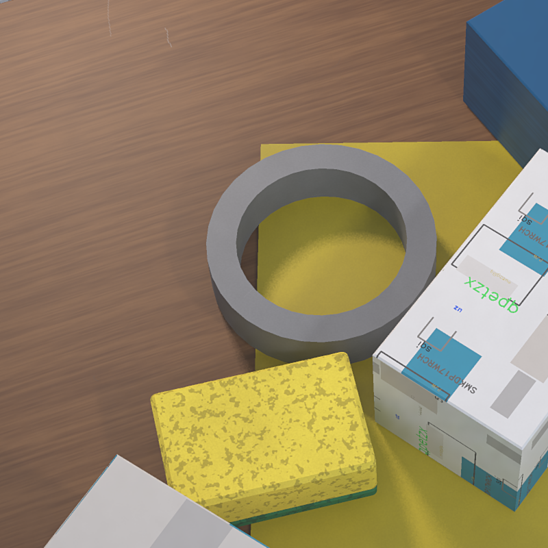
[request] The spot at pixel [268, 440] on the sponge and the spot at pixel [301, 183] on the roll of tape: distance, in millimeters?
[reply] 139
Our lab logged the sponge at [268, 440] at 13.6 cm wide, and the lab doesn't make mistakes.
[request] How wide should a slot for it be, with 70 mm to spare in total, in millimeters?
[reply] 206
